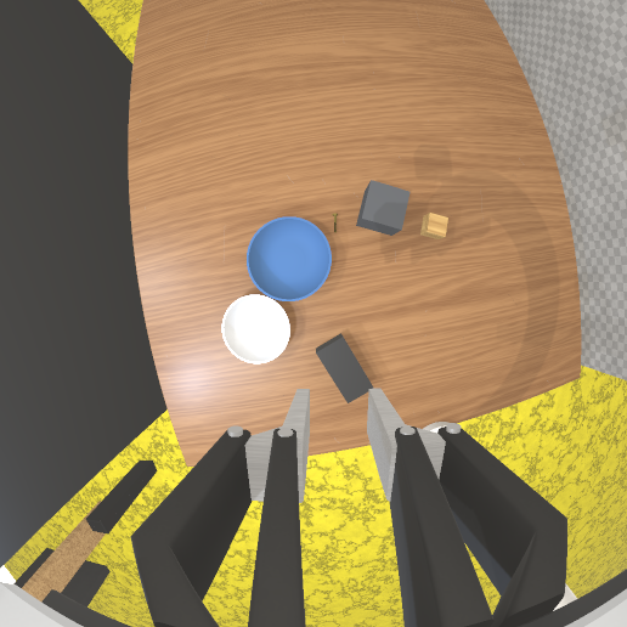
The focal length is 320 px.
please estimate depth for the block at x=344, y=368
41.3 cm
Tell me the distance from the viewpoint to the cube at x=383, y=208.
36.9 cm
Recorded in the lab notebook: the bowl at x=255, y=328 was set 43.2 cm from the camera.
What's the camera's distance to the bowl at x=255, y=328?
43.2 cm
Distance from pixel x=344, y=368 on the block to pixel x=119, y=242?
64.9 cm
